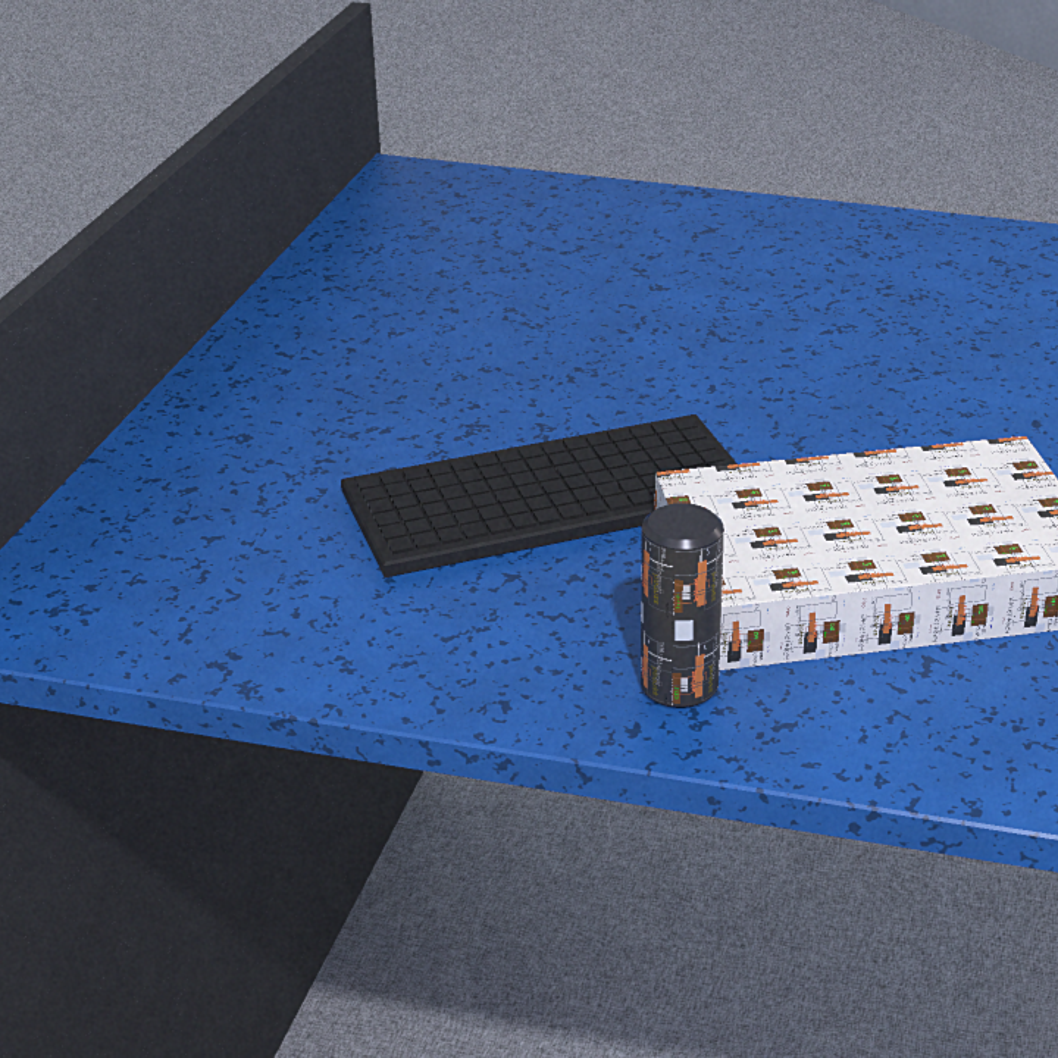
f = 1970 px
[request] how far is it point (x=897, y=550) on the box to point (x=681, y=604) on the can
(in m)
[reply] Close to 0.2 metres.
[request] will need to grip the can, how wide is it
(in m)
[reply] It's about 0.05 metres across.
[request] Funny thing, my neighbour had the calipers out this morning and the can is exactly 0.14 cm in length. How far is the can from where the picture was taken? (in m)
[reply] The camera is 1.27 metres from the can.
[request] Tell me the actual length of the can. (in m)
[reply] 0.14 cm can't be right. It looks like about 0.14 metres.
